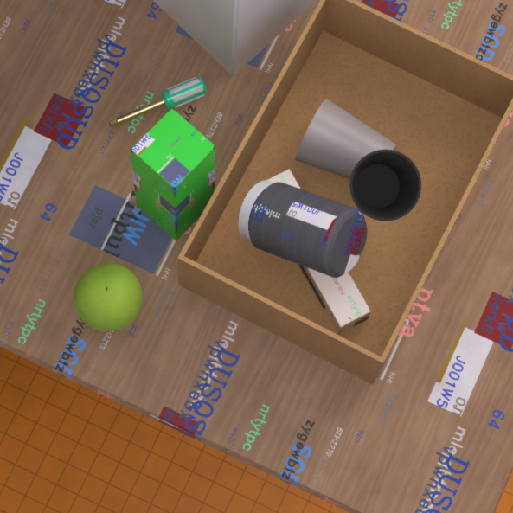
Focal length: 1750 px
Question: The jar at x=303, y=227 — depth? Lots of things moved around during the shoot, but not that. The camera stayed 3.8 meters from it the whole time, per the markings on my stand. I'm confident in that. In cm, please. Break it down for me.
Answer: Depth ≈ 380.0 cm (from the question)
Answer: 380.0 cm
